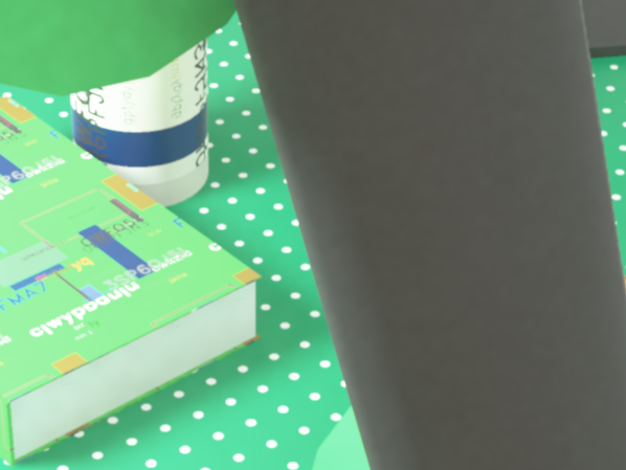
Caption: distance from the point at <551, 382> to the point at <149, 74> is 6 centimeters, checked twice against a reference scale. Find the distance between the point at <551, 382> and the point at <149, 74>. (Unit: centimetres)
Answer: 6 centimeters
